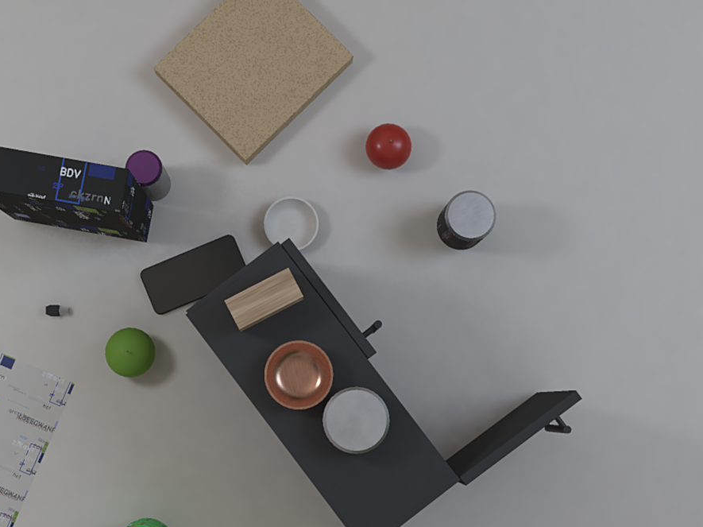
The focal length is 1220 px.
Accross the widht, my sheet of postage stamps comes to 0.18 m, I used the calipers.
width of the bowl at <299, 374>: 0.09 m
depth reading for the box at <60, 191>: 1.58 m
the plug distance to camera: 1.84 m
